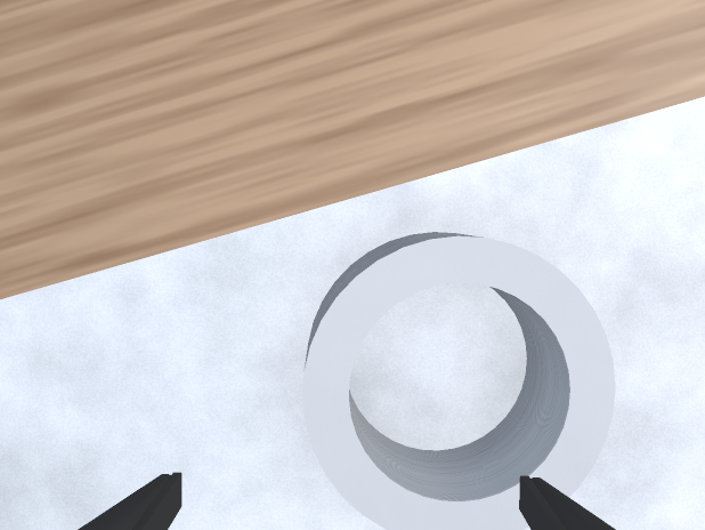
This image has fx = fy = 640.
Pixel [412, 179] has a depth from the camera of 26.1 cm.
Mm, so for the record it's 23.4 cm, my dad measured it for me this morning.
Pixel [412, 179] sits 23.4 cm from the camera.
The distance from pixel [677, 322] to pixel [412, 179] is 11.3 cm.
